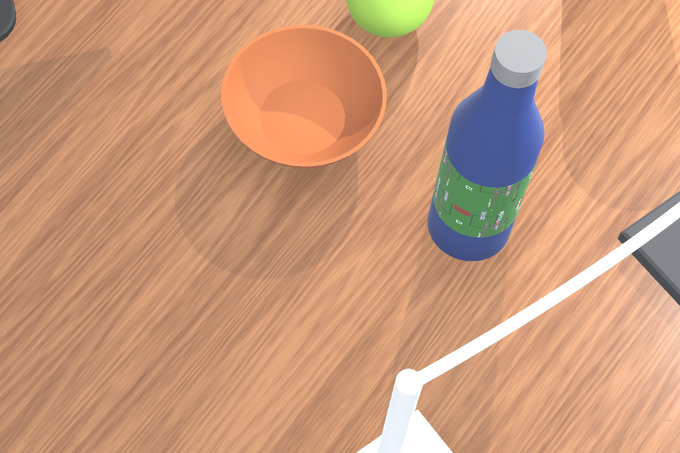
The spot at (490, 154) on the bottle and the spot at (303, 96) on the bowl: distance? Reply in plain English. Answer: It comes to 8.8 in.
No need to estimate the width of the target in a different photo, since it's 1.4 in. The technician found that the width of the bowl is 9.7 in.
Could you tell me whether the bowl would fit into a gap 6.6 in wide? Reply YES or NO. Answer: NO
